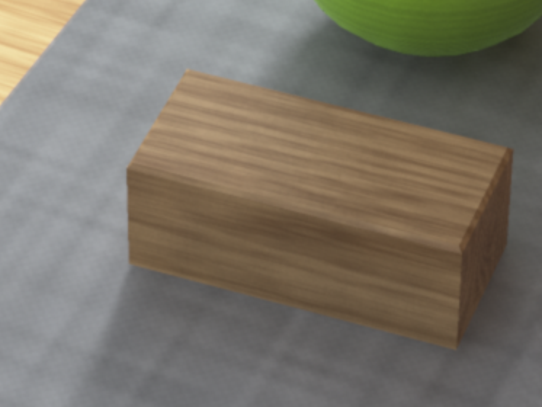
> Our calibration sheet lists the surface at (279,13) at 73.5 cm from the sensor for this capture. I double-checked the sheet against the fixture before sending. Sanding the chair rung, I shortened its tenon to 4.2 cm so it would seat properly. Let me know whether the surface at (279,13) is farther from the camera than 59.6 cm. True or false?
True.
